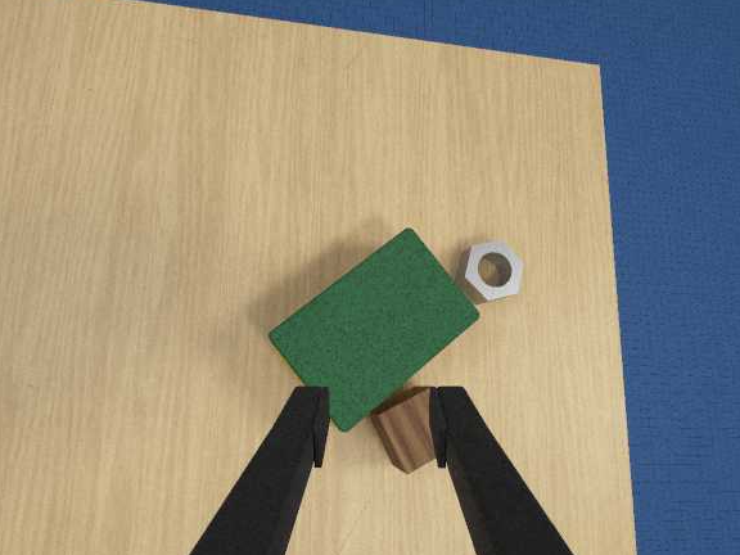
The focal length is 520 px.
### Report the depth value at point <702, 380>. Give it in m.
1.145

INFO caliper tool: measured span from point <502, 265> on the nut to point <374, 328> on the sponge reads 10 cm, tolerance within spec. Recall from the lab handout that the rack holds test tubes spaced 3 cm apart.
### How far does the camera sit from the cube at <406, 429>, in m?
0.26

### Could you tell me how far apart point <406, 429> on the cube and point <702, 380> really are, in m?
1.167

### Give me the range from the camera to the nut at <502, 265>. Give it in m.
0.312

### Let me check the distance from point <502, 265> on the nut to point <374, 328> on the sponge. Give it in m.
0.1

